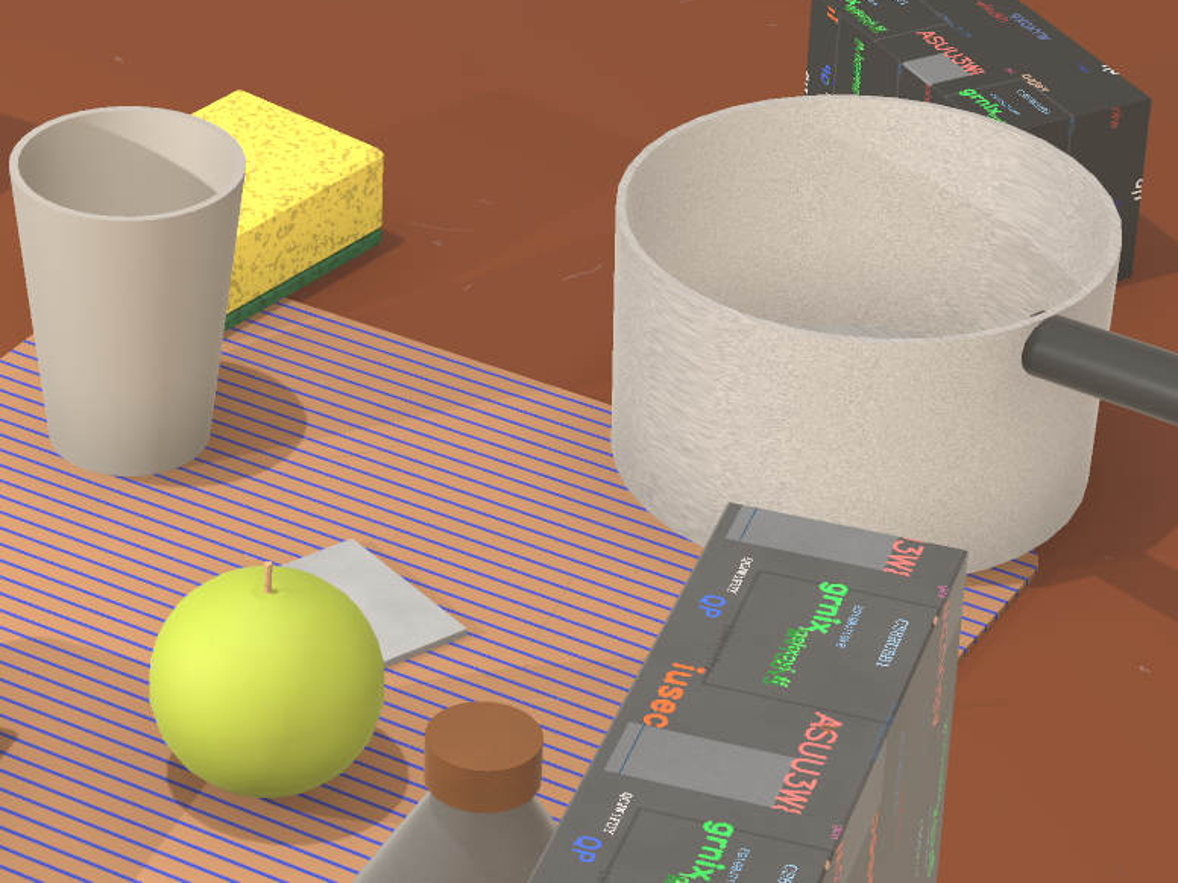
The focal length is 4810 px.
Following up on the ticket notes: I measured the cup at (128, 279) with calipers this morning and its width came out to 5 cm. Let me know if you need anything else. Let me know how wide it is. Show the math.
Actual size ≈ 5.0 cm, as given
There's nothing to calculate: the width is 5.0 cm.
